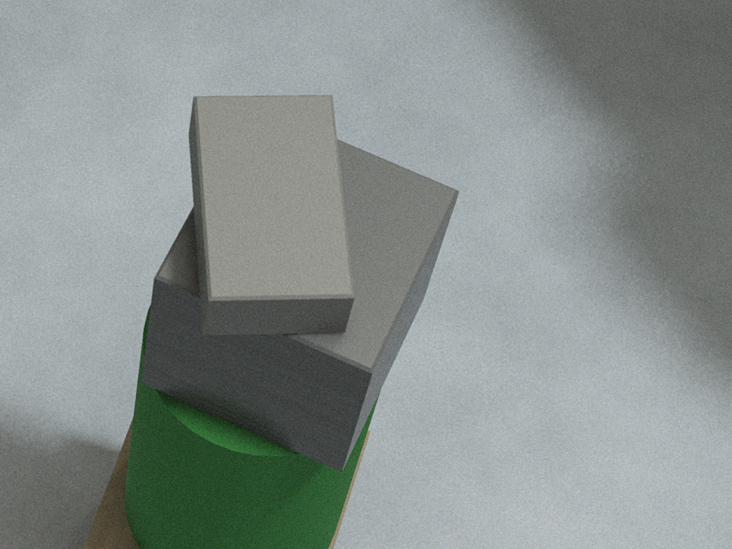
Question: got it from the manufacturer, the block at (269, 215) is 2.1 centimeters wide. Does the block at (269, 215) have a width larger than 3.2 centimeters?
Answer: No

